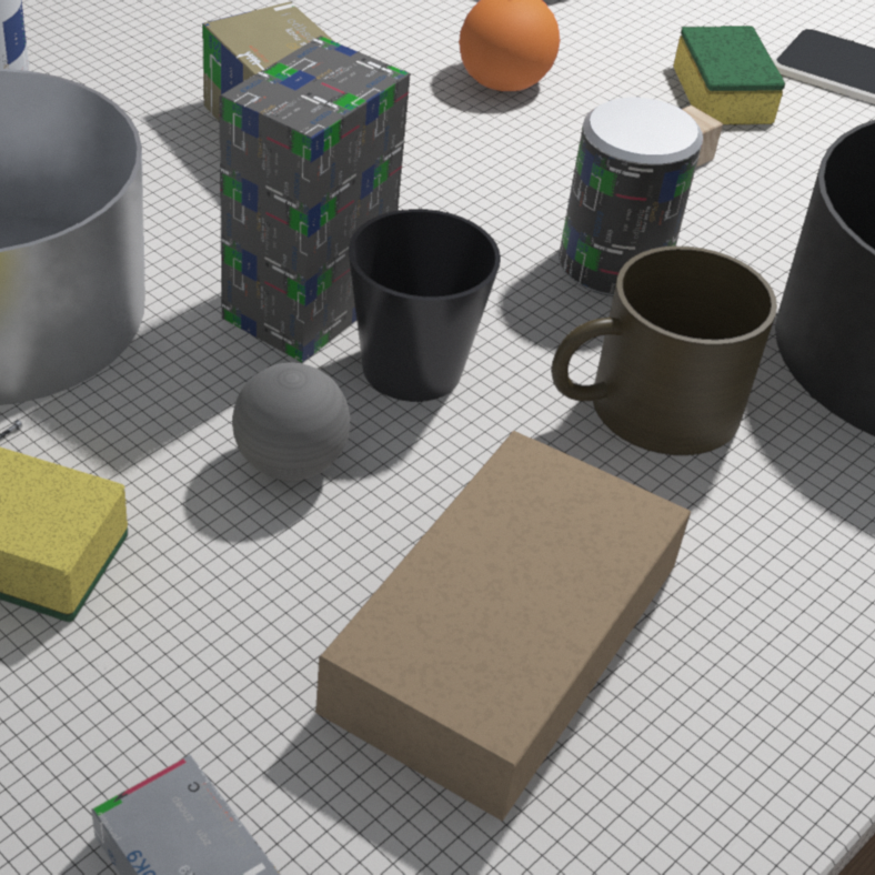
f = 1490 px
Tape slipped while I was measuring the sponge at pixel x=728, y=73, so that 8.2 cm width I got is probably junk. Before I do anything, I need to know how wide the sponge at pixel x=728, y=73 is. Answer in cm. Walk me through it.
Depth ≈ 113.6 cm
Edges: (677, 75), (781, 75)
Span in the image = 781 − 677 = 104 px
Actual span = depth × span in the image ÷ focal length = 113.6 × 104 ÷ 1490 = 7.9 cm
